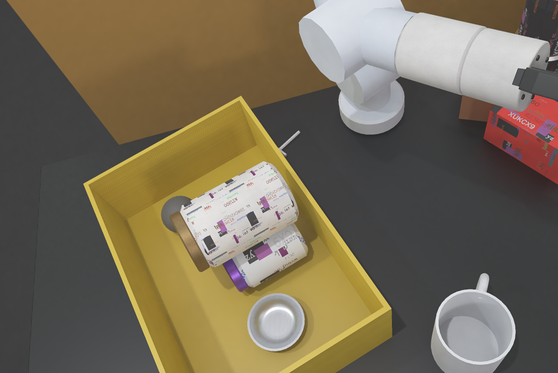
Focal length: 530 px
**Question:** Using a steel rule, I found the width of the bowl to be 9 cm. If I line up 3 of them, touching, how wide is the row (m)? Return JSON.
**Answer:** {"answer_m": 0.27}

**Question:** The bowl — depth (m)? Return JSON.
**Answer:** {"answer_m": 0.844}

